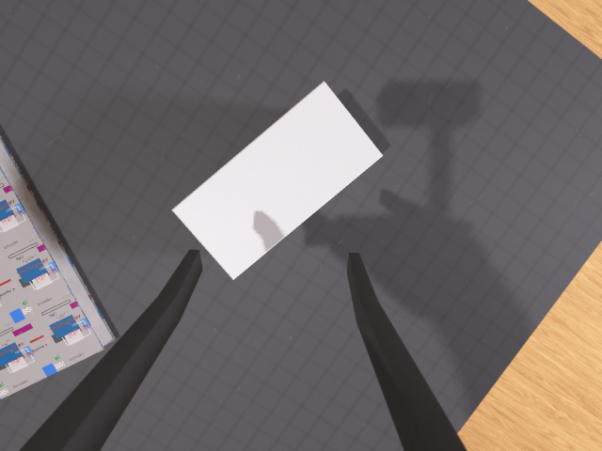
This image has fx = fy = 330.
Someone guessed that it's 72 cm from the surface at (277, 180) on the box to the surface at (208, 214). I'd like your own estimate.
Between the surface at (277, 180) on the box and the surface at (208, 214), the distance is 4.7 cm.
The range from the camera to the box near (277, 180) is 19.7 cm.
